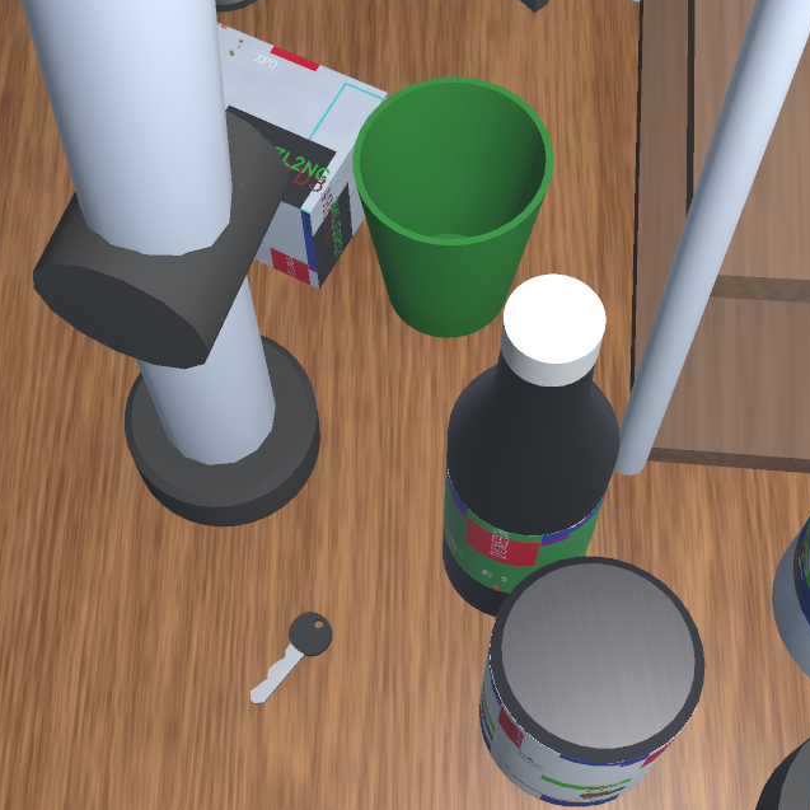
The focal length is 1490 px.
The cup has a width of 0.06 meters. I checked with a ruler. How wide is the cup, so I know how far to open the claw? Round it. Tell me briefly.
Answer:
The stated value is 0.06 meters.
